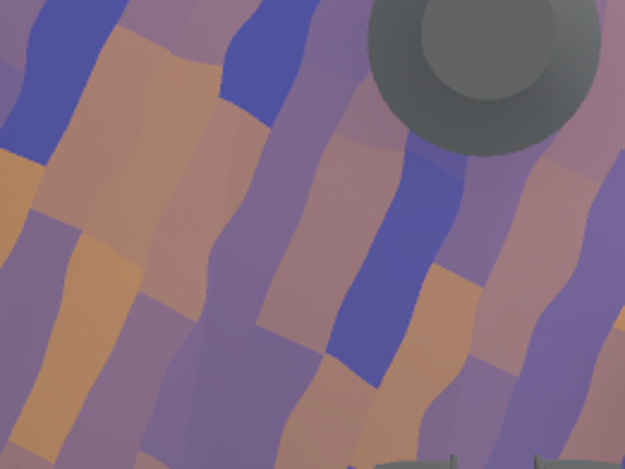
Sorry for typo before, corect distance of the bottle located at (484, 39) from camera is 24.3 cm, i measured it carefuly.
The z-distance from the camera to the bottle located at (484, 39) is 24.3 cm.
